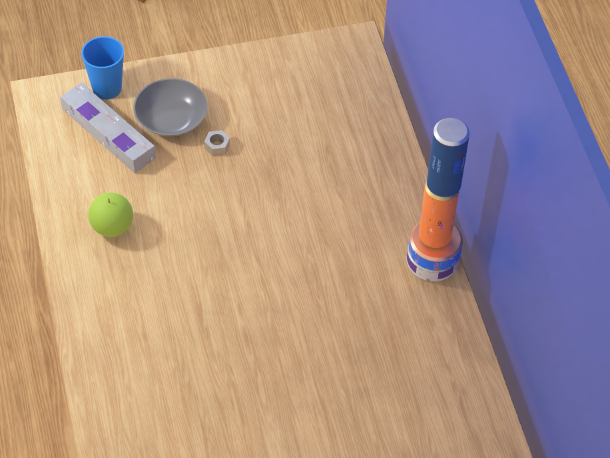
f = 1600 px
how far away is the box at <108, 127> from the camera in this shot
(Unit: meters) Approximately 2.73 meters.
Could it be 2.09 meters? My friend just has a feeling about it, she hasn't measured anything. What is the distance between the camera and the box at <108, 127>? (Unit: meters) Approximately 2.73 meters.
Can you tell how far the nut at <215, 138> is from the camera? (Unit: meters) Approximately 2.75 meters.
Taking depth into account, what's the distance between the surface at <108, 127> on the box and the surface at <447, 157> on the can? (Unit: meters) Approximately 0.66 meters.
